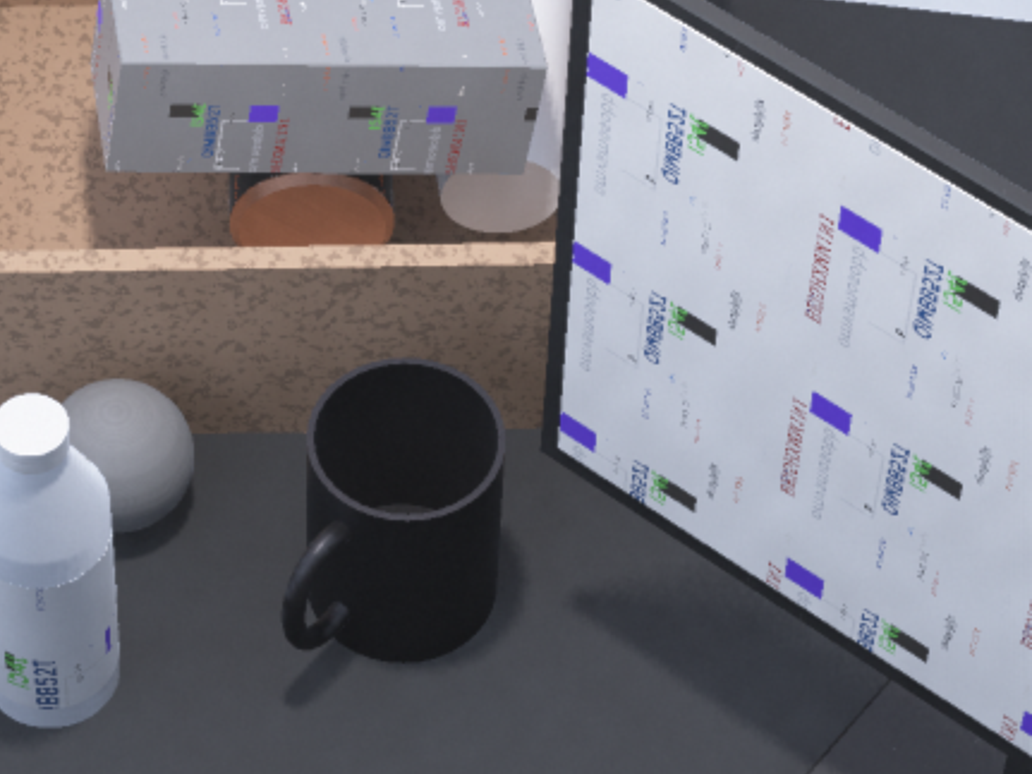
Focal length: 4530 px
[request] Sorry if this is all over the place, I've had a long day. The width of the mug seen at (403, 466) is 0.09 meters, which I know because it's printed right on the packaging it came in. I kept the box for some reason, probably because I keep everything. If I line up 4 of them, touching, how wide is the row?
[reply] 0.36 meters
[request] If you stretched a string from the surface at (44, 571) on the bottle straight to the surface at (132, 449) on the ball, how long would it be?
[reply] Approximately 0.13 meters
